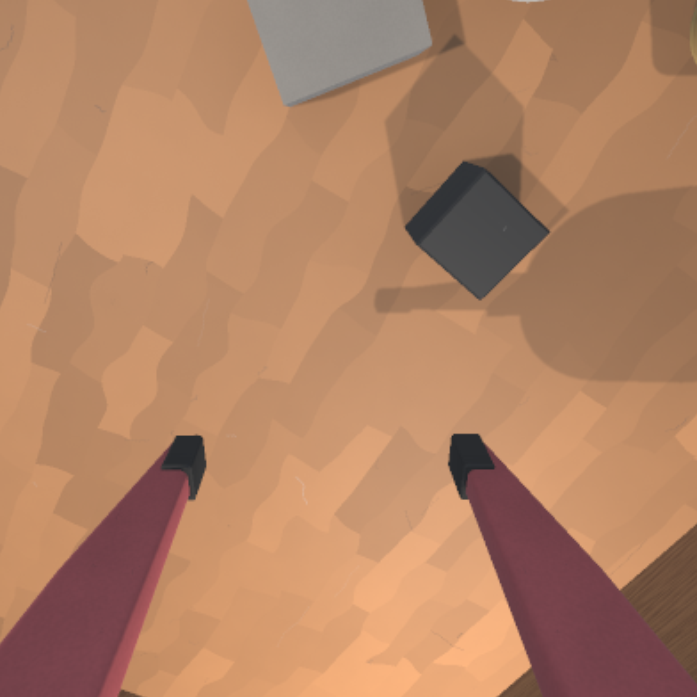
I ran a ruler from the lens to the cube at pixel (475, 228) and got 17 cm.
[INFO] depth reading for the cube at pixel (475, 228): 17 cm.
